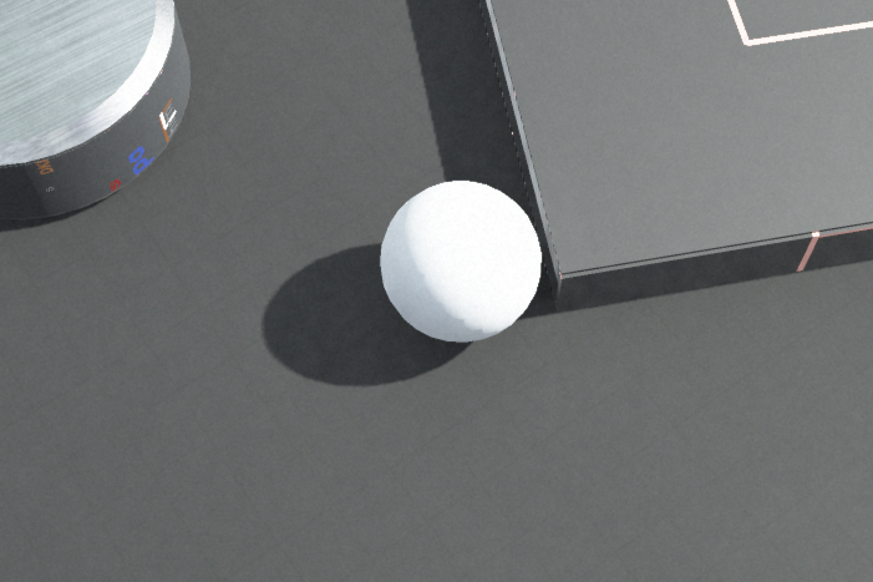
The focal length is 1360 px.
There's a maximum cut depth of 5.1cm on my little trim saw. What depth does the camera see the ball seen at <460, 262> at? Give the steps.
Real size ≈ 3.9 cm
Edge pixels: (380, 261), (539, 261)
Apparent size = 539 − 380 = 159 px
Distance from the camera = focal length × real size ÷ apparent size = 1360 × 3.9 ÷ 159 = 33.4 cm
